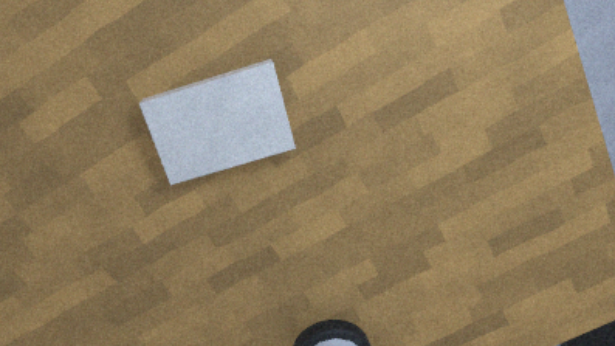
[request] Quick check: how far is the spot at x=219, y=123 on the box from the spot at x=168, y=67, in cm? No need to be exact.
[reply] Approx. 7 centimetres.
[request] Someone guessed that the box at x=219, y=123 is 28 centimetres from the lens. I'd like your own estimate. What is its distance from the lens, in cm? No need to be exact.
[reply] Approx. 41 centimetres.
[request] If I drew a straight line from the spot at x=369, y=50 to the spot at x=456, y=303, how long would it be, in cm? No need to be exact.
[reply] Approx. 29 centimetres.
